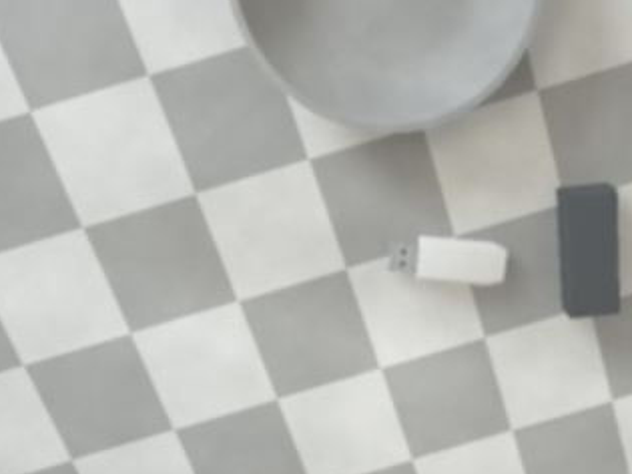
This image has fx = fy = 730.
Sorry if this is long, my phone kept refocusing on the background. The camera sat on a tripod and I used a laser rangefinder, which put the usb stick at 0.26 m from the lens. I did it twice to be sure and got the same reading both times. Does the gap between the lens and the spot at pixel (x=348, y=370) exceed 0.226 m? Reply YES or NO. YES
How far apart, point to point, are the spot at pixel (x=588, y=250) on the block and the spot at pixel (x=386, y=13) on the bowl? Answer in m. 0.122
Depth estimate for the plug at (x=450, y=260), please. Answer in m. 0.3
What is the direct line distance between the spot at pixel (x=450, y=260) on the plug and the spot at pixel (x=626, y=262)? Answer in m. 0.079
